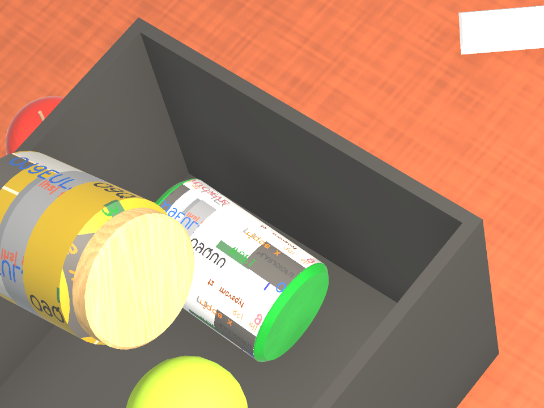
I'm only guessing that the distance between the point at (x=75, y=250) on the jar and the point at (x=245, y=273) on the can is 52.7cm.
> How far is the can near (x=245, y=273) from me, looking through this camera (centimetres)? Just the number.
129.4
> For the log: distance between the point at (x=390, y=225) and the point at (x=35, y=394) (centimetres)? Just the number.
26.9
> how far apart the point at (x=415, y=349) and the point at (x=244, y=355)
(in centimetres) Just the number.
18.1
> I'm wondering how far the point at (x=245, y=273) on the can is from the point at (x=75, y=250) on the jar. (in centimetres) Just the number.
16.7
